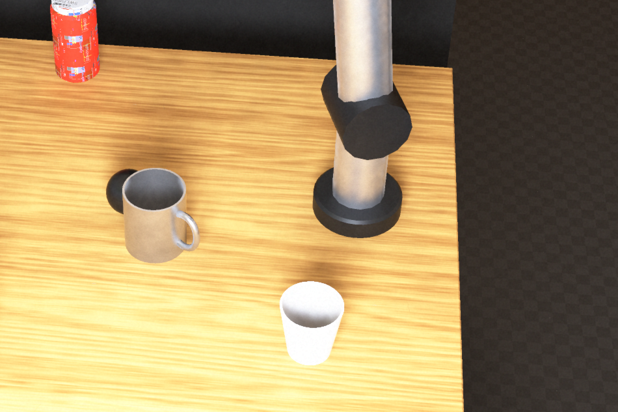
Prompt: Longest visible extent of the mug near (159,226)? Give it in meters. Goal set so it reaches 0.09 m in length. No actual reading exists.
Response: 0.13 m

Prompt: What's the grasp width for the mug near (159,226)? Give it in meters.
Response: 0.09 m

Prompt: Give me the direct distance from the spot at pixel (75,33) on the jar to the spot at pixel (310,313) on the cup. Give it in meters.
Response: 0.63 m

